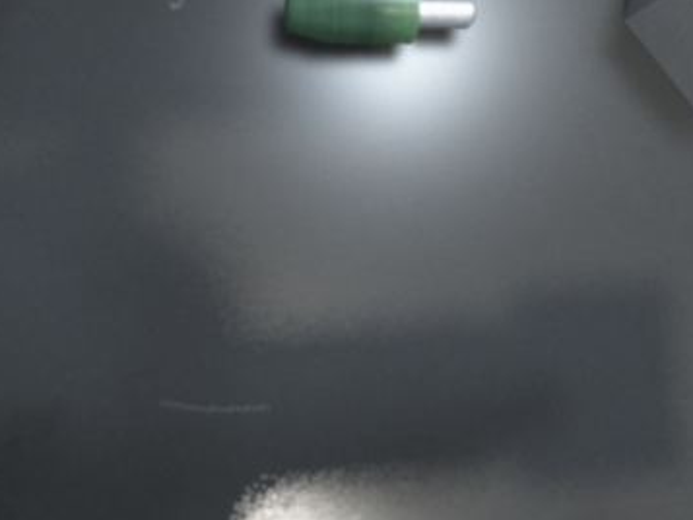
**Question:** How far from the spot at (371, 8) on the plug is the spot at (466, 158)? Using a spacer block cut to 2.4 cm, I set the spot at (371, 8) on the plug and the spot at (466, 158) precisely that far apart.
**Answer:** 2.4 cm

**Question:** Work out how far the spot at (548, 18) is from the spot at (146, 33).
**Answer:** Roughly 5.5 cm

